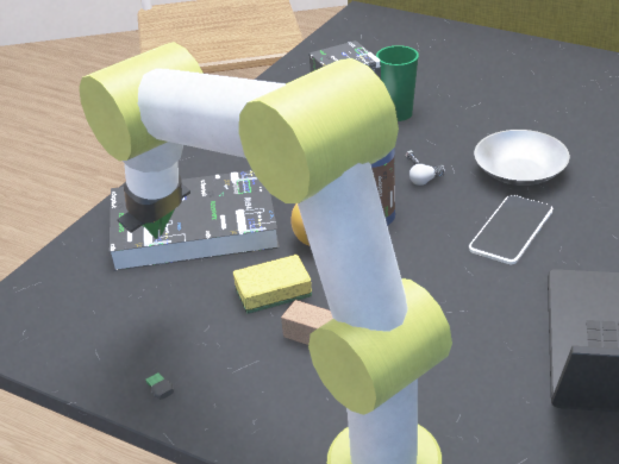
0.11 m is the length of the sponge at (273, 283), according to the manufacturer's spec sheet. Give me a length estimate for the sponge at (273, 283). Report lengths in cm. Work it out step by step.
Actual span = 11.0 cm (your figure)
No estimate is needed, so the answer is 11.0 cm.
